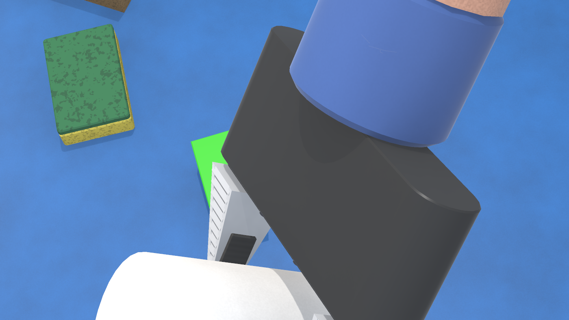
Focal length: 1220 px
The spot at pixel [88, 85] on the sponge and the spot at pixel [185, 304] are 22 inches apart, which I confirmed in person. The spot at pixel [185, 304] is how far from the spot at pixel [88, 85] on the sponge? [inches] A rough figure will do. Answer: Straight-line distance, the spot at pixel [88, 85] on the sponge to the spot at pixel [185, 304]: 22 inches.
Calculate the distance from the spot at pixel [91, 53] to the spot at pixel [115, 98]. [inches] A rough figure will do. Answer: From the spot at pixel [91, 53] to the spot at pixel [115, 98] it is 2 inches.
